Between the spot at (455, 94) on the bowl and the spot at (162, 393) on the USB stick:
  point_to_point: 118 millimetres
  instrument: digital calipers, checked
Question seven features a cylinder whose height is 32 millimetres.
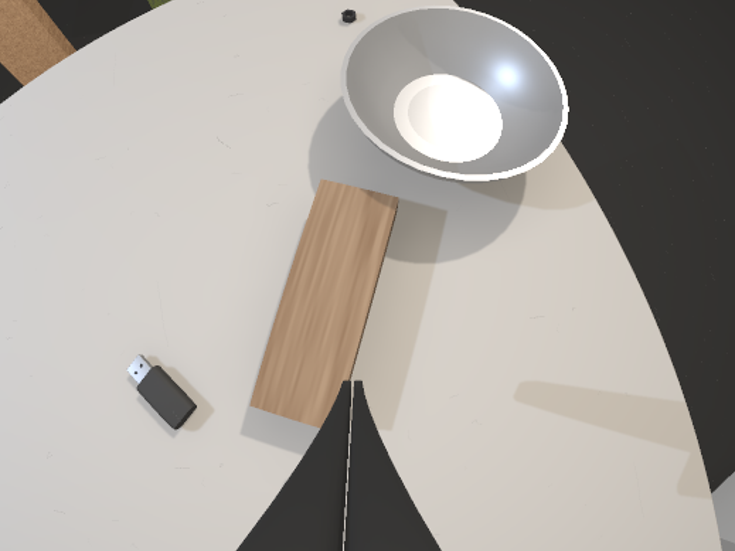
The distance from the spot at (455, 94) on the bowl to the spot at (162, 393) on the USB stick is 118 millimetres.
